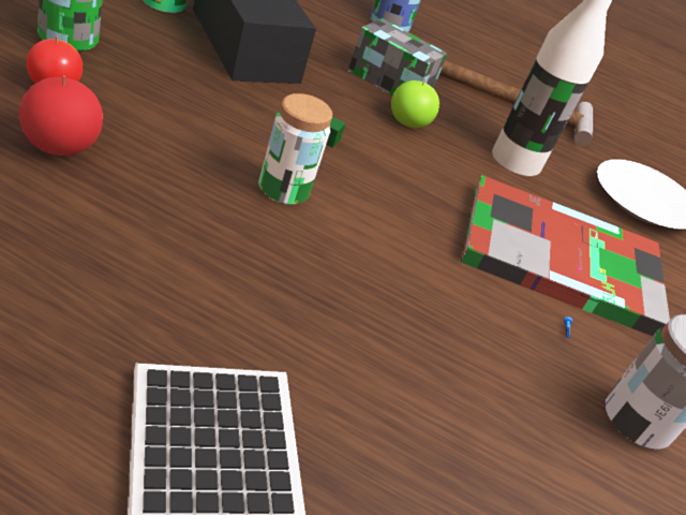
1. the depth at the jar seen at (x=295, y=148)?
About 848 mm.
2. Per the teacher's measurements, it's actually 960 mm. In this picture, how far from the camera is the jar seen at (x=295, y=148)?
The depth is 960 mm.
